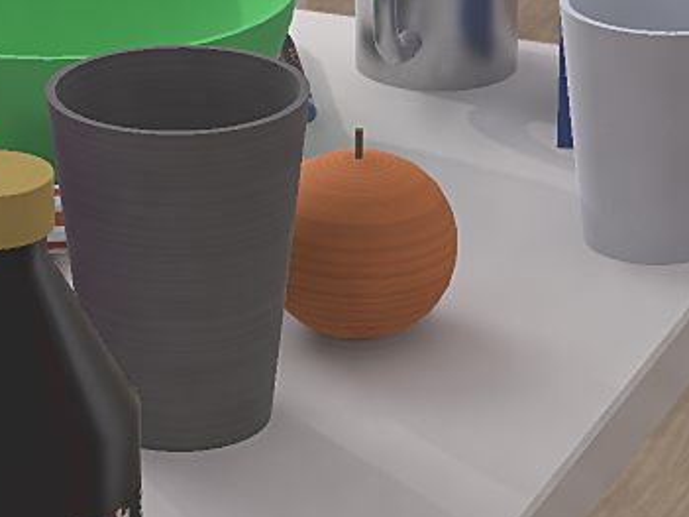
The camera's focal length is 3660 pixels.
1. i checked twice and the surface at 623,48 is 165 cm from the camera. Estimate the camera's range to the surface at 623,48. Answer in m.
1.65 meters
